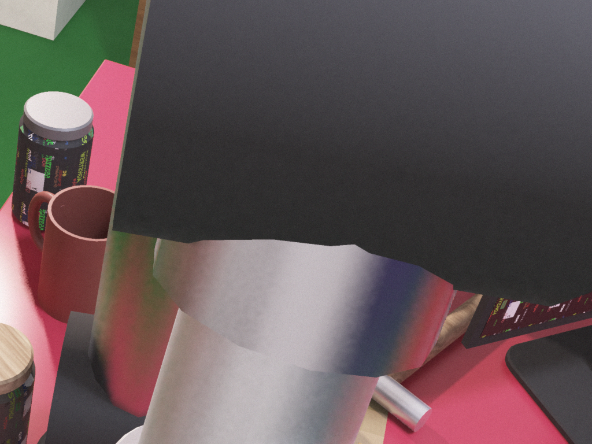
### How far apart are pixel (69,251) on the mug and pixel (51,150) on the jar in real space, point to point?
125mm

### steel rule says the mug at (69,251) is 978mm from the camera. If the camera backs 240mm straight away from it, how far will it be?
1218mm

